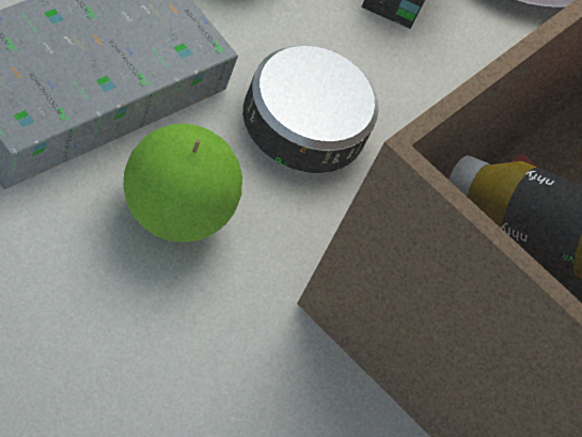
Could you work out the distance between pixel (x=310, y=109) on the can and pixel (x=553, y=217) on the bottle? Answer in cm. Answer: A straight line from pixel (x=310, y=109) on the can to pixel (x=553, y=217) on the bottle would be 21.7cm long.
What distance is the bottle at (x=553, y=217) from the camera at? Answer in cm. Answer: The range from the camera to the bottle at (x=553, y=217) is 76cm.
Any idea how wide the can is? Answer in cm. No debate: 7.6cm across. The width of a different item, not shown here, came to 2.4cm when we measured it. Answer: For the can, the width is 7.6cm.
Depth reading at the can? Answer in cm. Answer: The camera depth at the can is 85.3cm.
